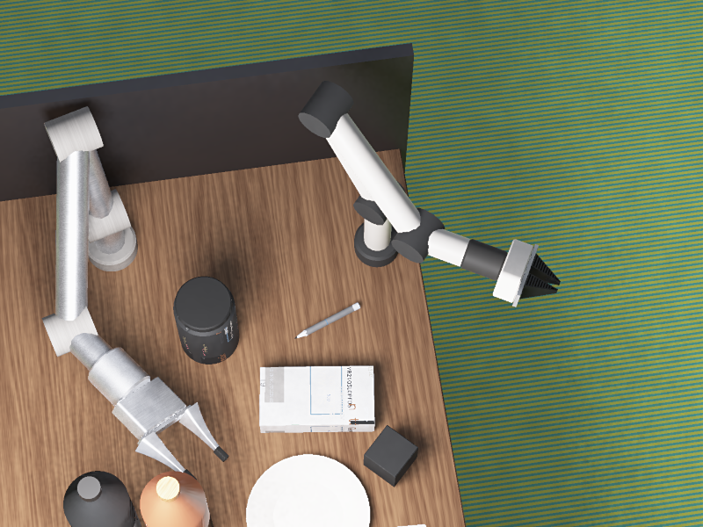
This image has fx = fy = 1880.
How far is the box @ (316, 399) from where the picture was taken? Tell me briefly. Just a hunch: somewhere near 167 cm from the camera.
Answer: The box @ (316, 399) is at a depth of 276 cm.
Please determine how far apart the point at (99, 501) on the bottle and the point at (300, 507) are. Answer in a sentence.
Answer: From the point at (99, 501) on the bottle to the point at (300, 507) it is 39 cm.
